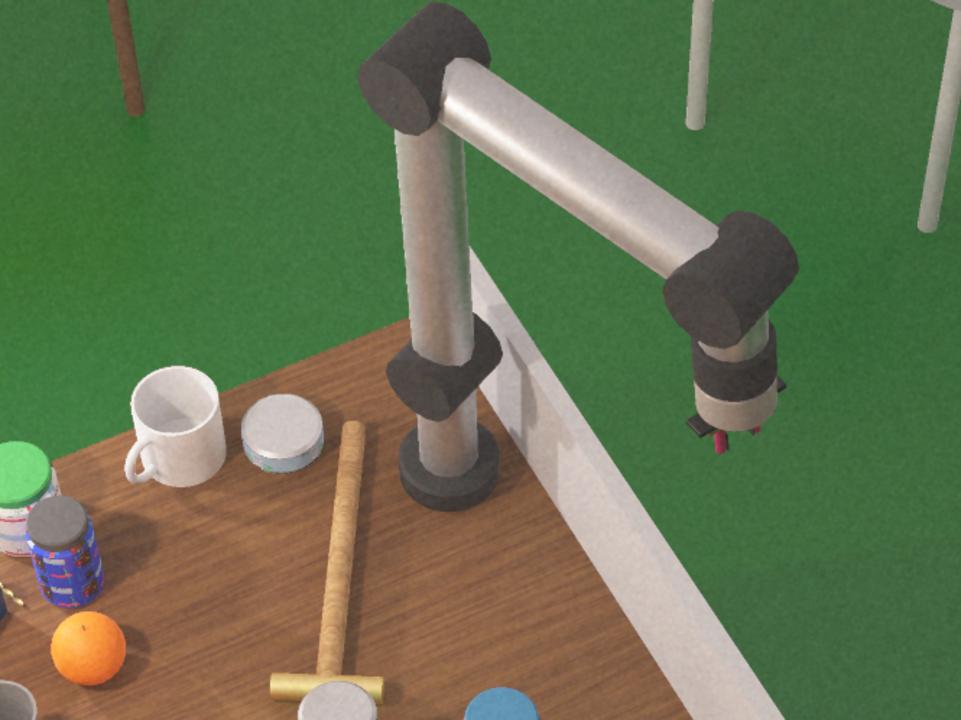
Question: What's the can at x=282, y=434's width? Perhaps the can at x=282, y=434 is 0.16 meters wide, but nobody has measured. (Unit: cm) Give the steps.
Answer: Depth ~ 287.1 cm
Edge pixels: (242, 433), (322, 433)
Size in pixels = 322 - 242 = 80 px
Focal length ~ 2760 px
Actual size = depth * size in pixels / focal length = 287.1 * 80 / 2760 = 8.3 cm
